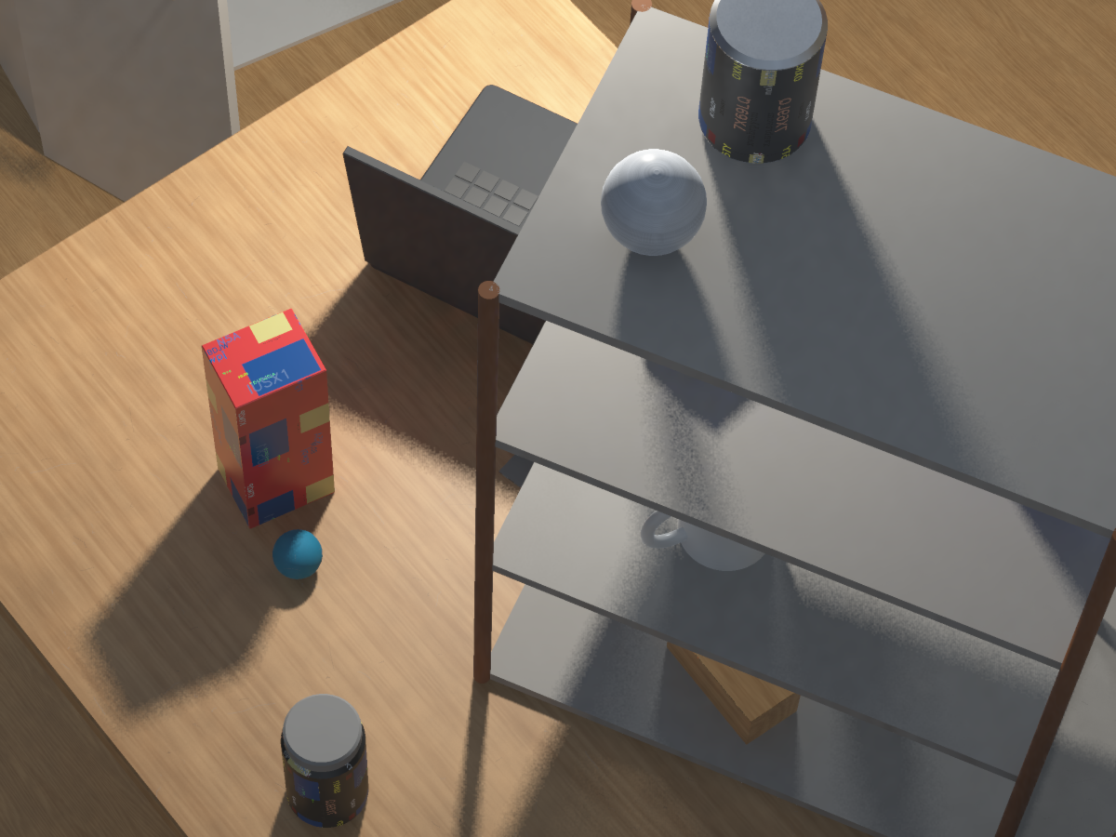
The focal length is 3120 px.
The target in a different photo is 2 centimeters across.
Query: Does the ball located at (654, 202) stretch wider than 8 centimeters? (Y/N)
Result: N
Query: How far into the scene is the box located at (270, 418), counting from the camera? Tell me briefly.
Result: 239 centimeters.
